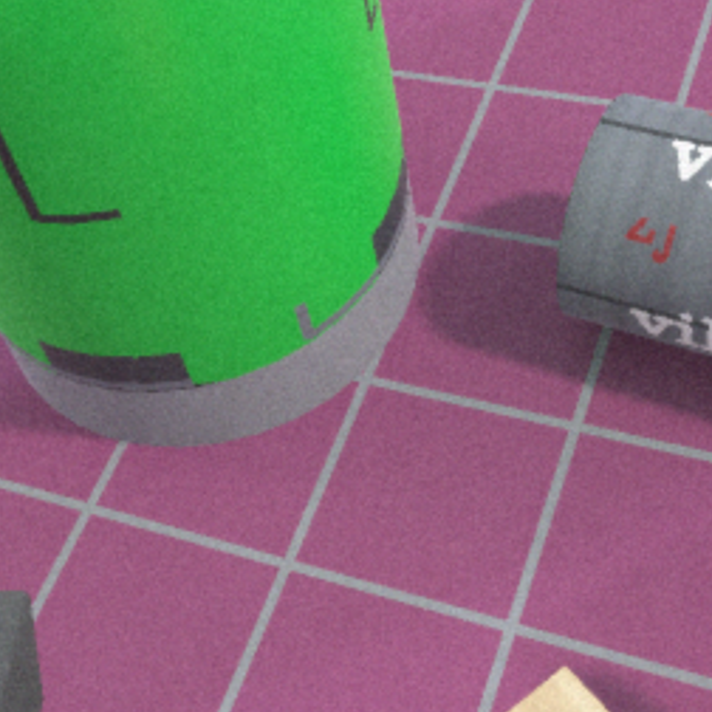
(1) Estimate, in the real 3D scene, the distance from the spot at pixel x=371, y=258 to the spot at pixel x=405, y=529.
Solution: 4 cm
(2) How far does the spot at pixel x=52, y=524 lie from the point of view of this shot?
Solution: 20 cm
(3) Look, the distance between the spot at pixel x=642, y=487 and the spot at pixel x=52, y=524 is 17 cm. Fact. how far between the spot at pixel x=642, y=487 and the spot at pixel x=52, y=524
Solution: 17 cm
